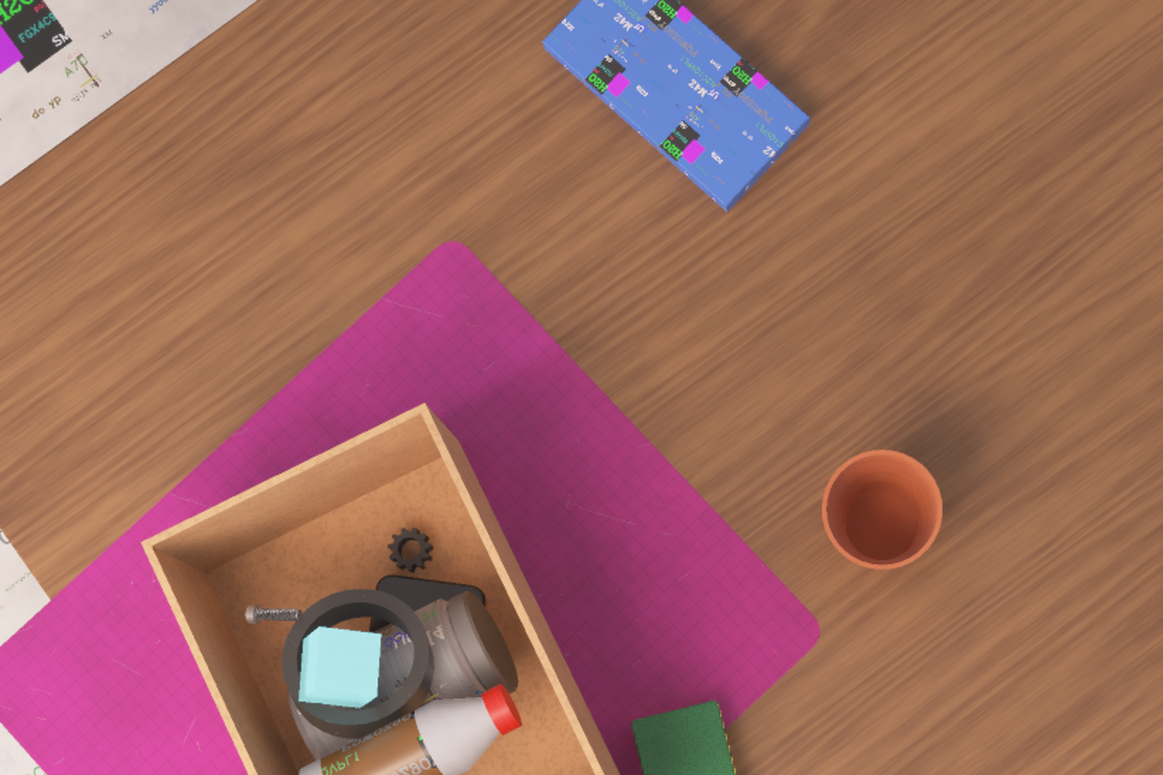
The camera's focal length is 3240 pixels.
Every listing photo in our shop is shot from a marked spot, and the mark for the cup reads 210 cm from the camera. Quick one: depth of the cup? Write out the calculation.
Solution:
Distance: about 210.0 cm (from the question)
Answer: 210.0 cm
